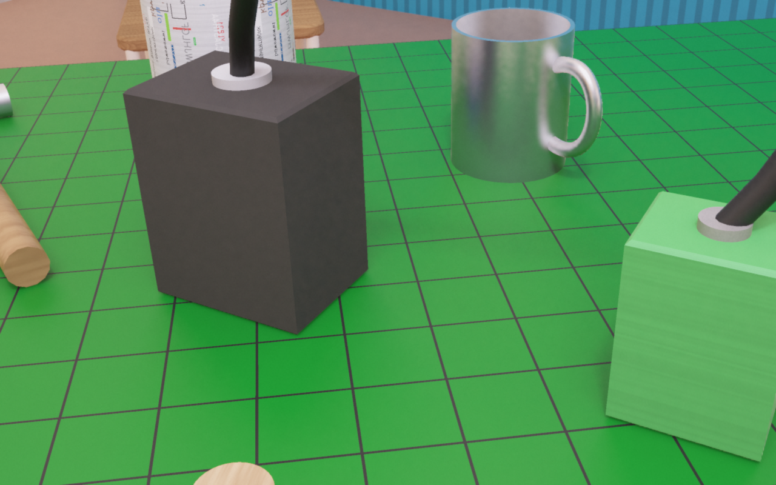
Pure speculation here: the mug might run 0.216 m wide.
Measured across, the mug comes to 0.101 m.
